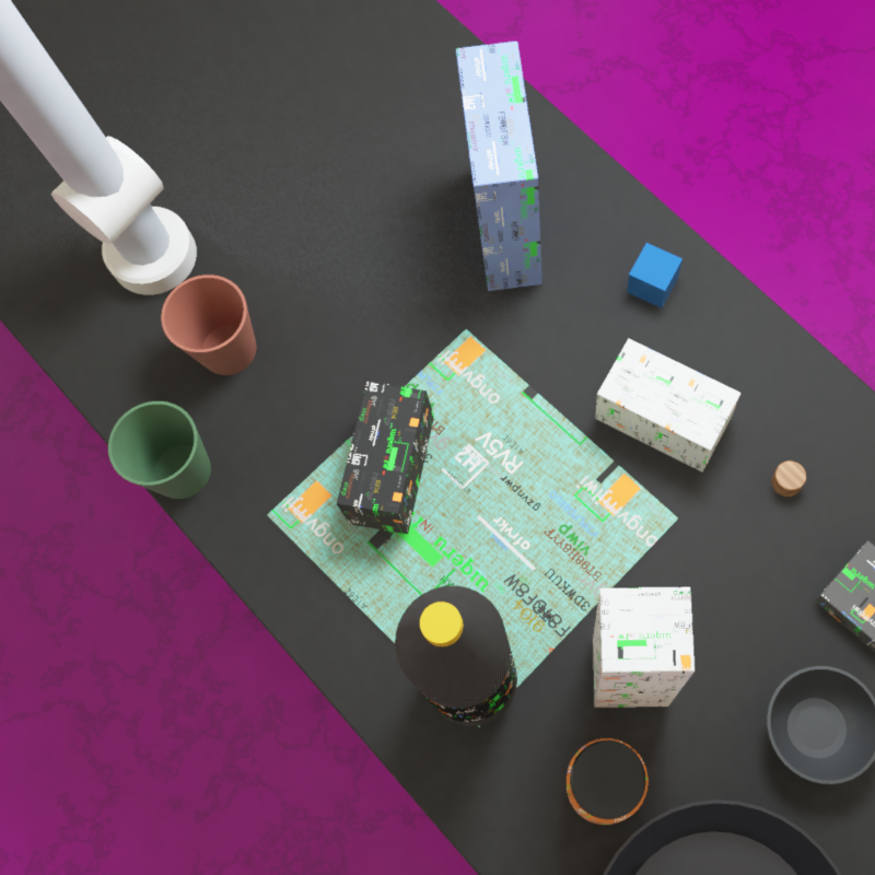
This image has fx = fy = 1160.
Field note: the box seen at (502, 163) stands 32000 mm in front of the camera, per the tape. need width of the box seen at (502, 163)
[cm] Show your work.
32000 mm can't be right, so I'll go by the picture.
Distance ≈ 108.1 cm
Opposite edges: (471, 170), (535, 161)
Size in pixels = √((535 − 471)² + (170 − 161)²) = 65 px
True size = distance × size in pixels ÷ focal length = 108.1 × 65 ÷ 1160 = 6.1 cm
